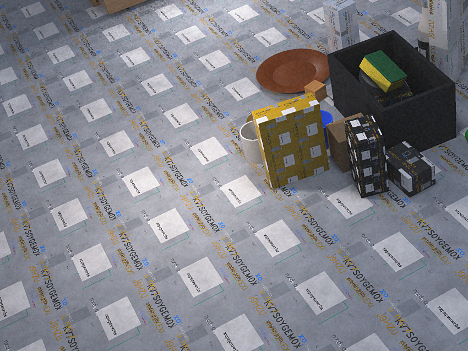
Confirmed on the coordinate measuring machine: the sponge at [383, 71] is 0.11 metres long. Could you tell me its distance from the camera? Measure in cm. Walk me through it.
Physical span ≈ 11.0 cm (from the question)
Endpoints: (367, 55), (399, 87)
Span in pixels = √((399 - 367)² + (87 - 55)²) = 45 px
Focal length ≈ 780 px
Distance = focal length · physical span / span in pixels = 780 · 11.0 / 45 = 190.7 cm
